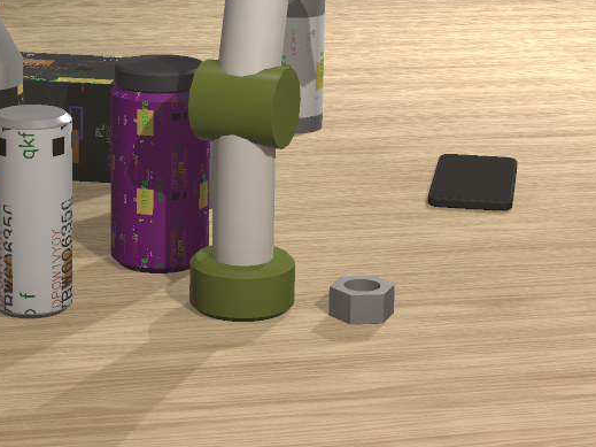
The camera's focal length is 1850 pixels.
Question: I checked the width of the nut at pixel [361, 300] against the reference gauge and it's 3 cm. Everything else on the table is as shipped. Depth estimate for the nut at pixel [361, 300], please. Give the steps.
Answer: Real size = 3.0 cm (your figure)
Opposite edges: (330, 300), (393, 300)
Size in pixels = 393 - 330 = 63 px
Depth = focal length * real size / size in pixels = 1850 * 3.0 / 63 = 88.1 cm
